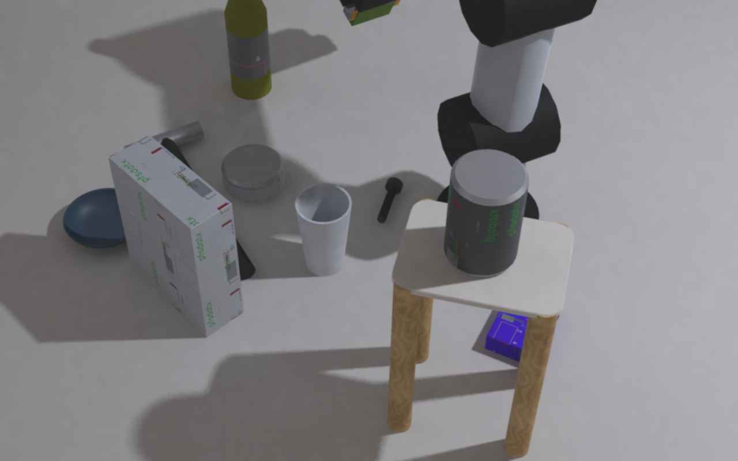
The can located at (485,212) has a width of 72 mm.
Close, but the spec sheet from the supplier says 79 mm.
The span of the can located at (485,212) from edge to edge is 79 mm.
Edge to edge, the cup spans 65 mm.
